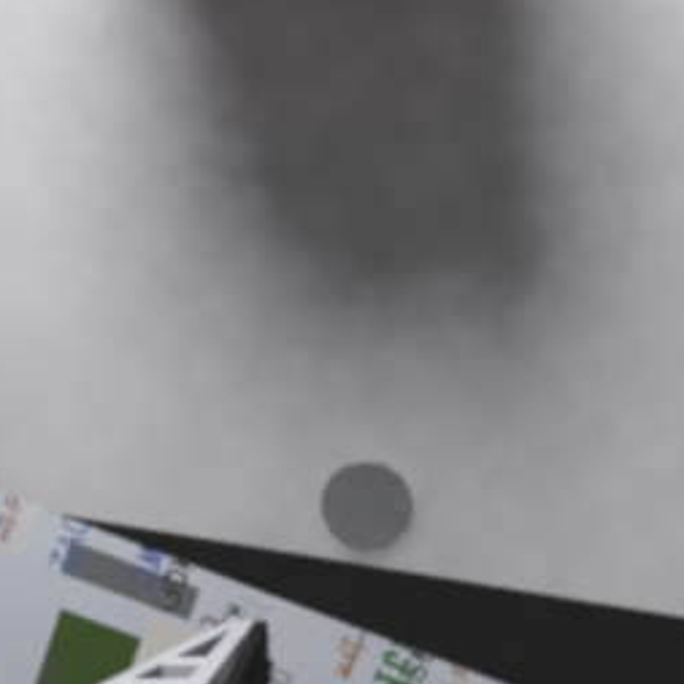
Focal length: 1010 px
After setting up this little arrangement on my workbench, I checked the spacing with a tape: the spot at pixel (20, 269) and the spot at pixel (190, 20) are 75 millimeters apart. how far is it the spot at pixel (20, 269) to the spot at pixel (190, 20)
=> Straight line: 75 millimeters.
